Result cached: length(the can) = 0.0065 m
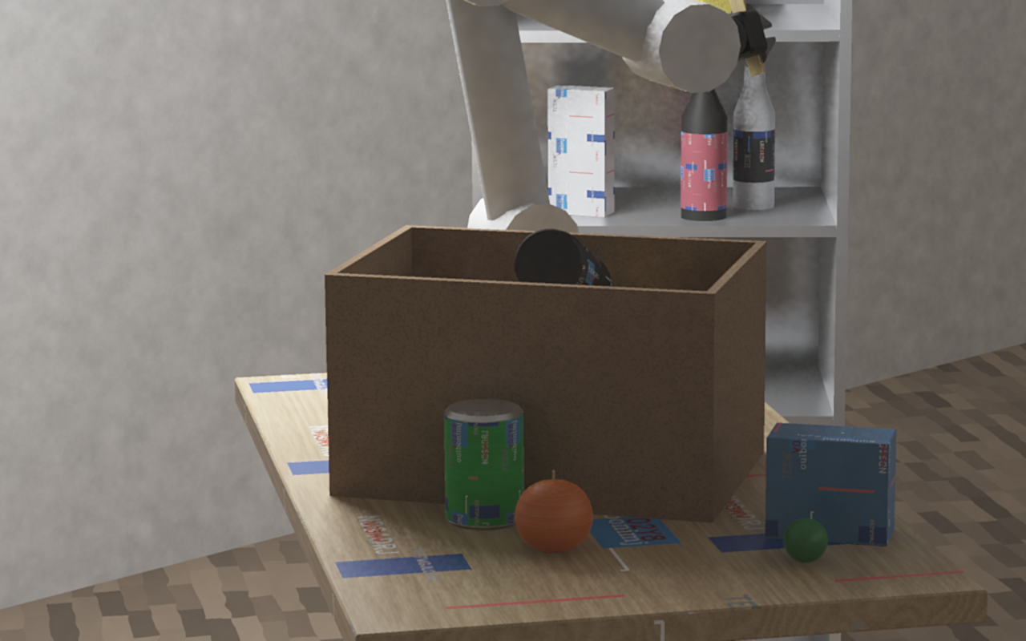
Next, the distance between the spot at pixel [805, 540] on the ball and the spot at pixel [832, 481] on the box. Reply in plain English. Looks like 0.09 m.
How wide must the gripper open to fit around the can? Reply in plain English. Probably around 0.07 m.
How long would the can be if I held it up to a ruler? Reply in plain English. 0.0065 m can't be right. It looks like about 0.12 m.
